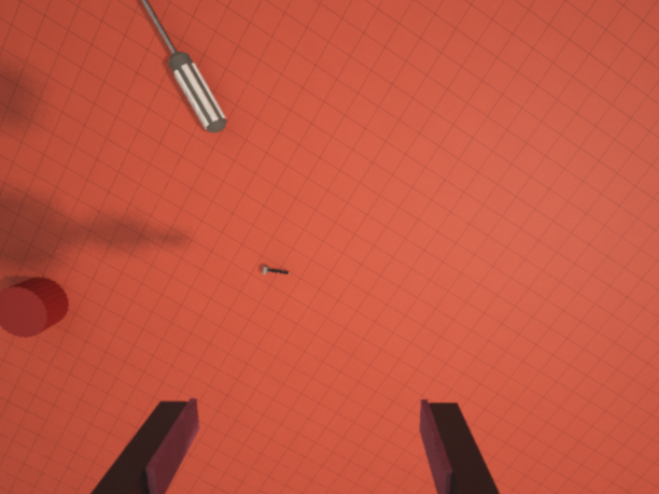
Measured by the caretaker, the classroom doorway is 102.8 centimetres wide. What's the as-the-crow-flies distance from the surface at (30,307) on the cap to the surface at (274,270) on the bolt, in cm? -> approx. 17 centimetres
